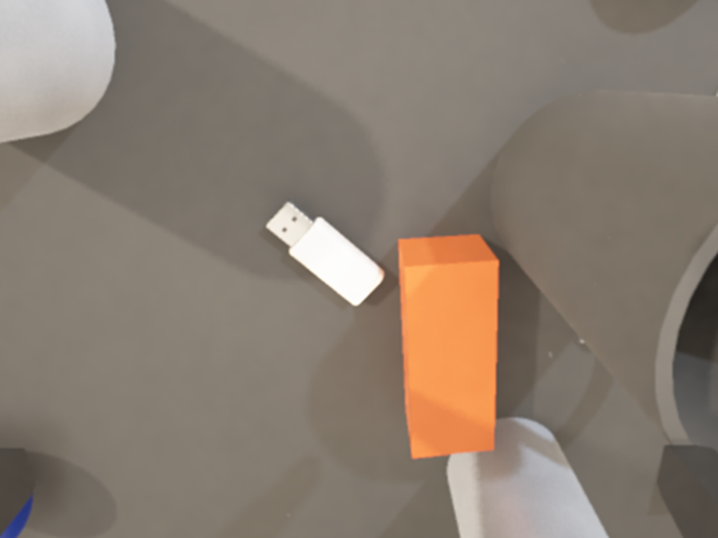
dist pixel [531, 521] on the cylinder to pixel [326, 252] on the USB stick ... 11.6 centimetres
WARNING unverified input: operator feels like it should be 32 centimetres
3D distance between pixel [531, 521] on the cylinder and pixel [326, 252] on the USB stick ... 11.6 centimetres
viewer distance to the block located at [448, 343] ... 16.7 centimetres
